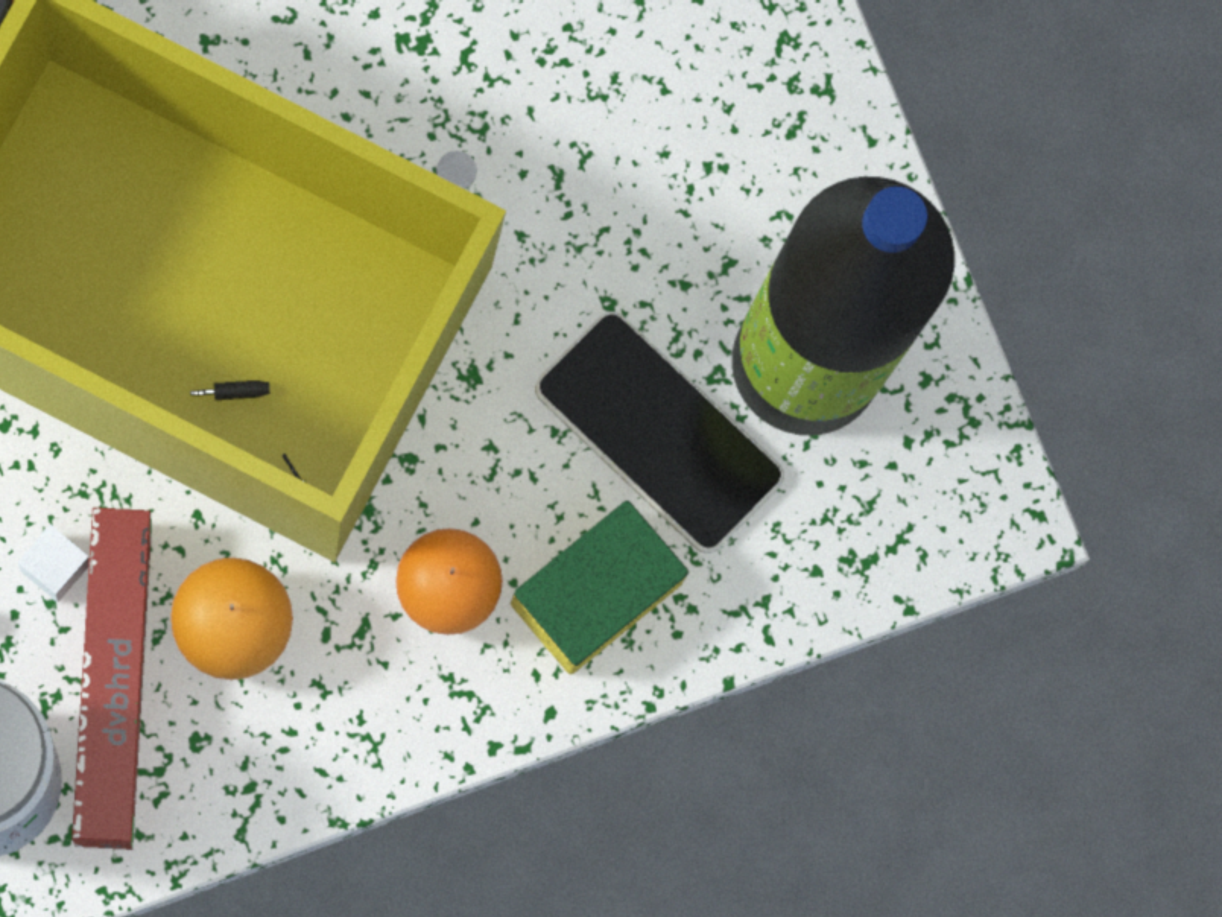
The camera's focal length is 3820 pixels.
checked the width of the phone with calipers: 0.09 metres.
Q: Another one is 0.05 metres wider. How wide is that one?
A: 0.14 metres
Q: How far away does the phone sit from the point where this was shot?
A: Around 2.89 metres
